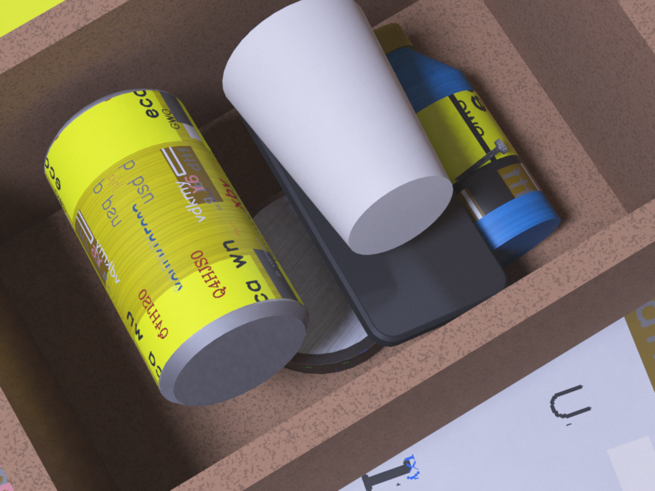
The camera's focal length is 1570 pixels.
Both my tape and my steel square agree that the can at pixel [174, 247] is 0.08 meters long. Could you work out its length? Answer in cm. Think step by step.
Real size ≈ 8.0 cm (given)
There's nothing to calculate: the length is 8.0 cm.
